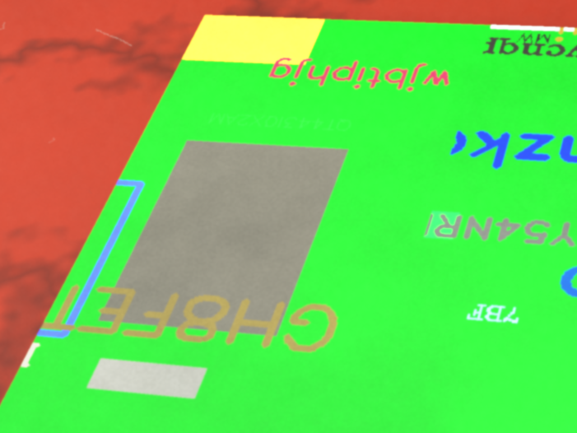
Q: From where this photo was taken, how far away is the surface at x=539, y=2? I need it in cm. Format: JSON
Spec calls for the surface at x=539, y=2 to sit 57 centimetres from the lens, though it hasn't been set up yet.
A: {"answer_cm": 44.3}
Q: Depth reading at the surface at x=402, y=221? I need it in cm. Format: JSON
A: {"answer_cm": 37.4}
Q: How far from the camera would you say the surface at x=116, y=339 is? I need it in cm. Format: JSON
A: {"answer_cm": 36.1}
